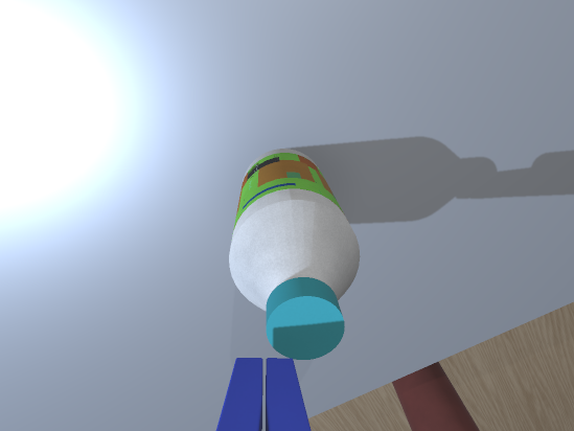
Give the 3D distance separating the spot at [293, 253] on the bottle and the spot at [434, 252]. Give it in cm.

21 cm

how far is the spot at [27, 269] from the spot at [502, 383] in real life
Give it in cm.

173 cm

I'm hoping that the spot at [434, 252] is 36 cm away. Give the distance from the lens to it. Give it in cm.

33 cm

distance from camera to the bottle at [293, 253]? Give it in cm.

16 cm

